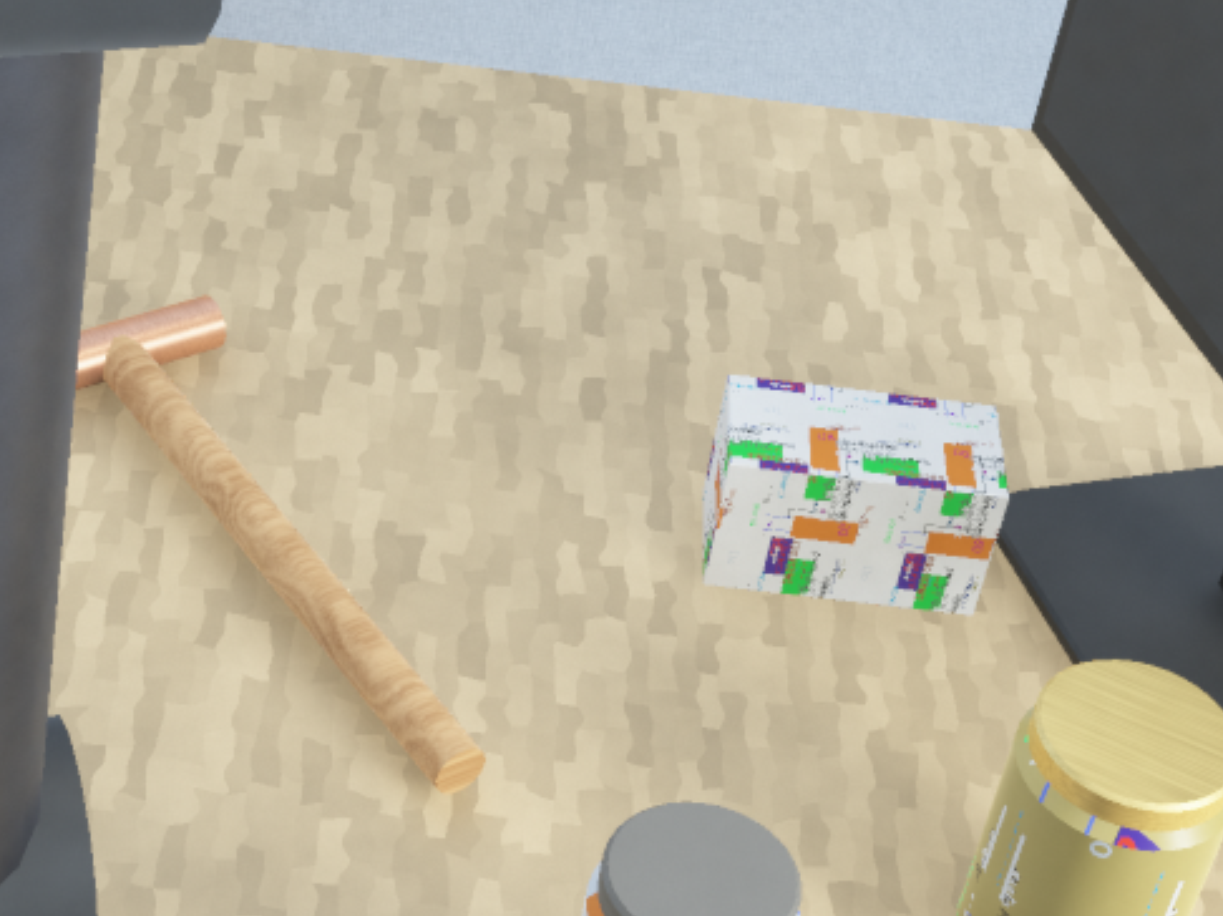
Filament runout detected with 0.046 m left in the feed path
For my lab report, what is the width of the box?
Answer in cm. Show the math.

Depth ≈ 124.5 cm
Opposite edges: (707, 478), (1002, 513)
Size in pixels = √((1002 − 707)² + (513 − 478)²) = 297 px
Focal length ≈ 2730 px
True size = depth × size in pixels / focal length = 124.5 × 297 / 2730 = 13.5 cm
